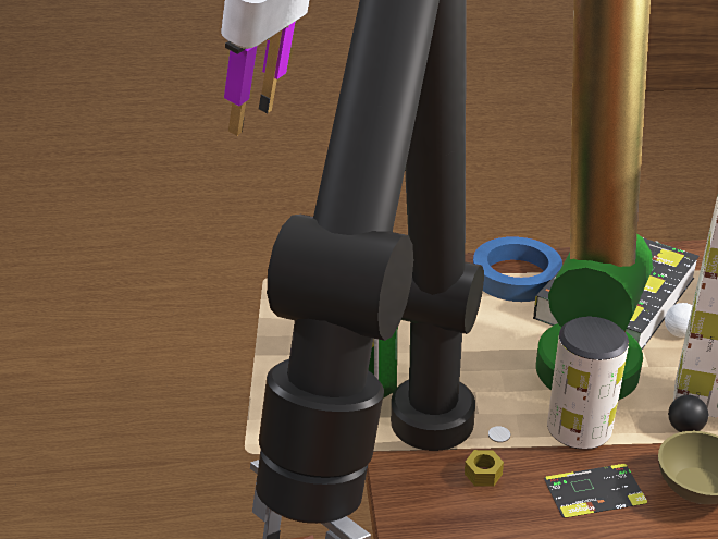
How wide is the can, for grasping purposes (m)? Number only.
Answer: 0.063
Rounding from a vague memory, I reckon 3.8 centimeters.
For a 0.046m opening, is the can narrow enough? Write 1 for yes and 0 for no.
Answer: 0
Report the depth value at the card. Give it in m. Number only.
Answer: 0.956
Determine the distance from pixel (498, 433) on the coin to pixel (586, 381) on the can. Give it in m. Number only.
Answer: 0.118
